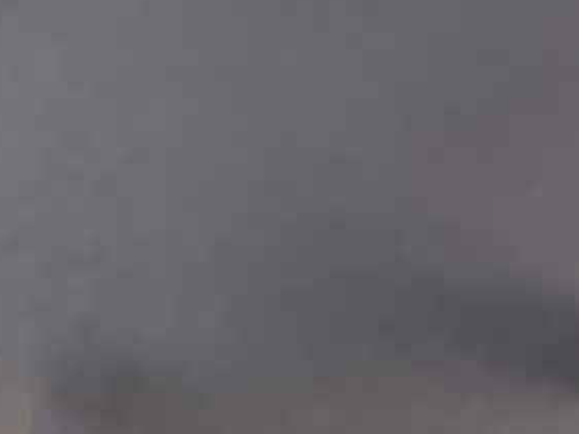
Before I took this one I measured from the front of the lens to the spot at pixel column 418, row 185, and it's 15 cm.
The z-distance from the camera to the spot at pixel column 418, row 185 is 15 cm.
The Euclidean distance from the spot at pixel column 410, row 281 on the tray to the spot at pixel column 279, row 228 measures 2.2 cm.
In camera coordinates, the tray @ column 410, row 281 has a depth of 14.9 cm.
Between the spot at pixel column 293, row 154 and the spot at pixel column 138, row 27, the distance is 3.1 cm.
